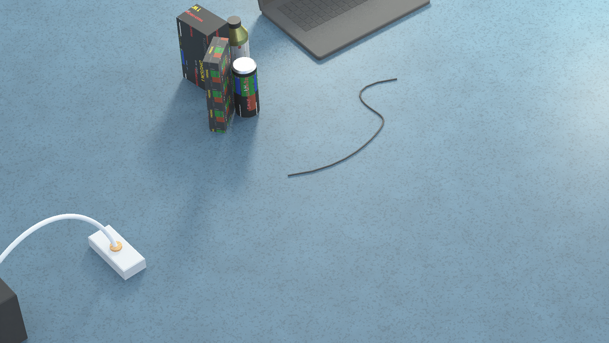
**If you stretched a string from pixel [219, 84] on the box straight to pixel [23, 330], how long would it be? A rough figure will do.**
0.7 m

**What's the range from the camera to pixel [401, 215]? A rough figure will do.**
3 m

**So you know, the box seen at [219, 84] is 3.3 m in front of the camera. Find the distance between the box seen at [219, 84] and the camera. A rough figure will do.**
3.3 m

